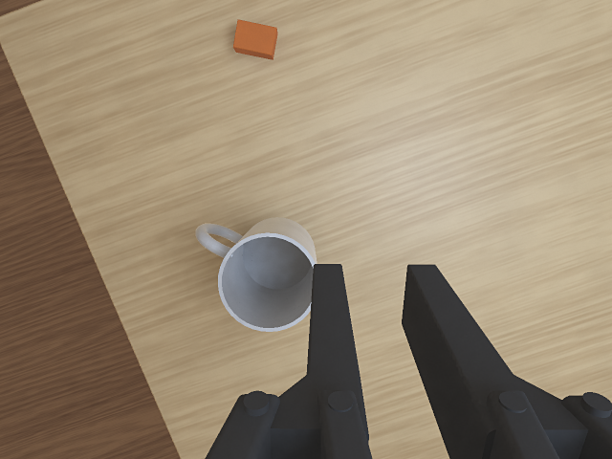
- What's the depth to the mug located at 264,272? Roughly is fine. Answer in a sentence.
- The mug located at 264,272 has a depth from the camera of 43 cm.
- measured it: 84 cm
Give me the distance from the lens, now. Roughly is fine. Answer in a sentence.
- The mug located at 264,272 sits 84 cm from the camera.
